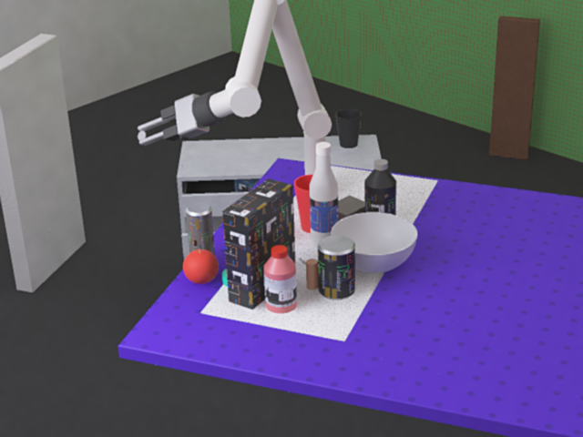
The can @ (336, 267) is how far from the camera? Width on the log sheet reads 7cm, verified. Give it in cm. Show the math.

Physical size ~ 7.0 cm (from the question)
Edge pixels: (318, 267), (354, 267)
Apparent size = 354 - 318 = 36 px
Focal length ~ 1070 px
Distance = focal length * physical size / apparent size = 1070 * 7.0 / 36 = 208.1 cm
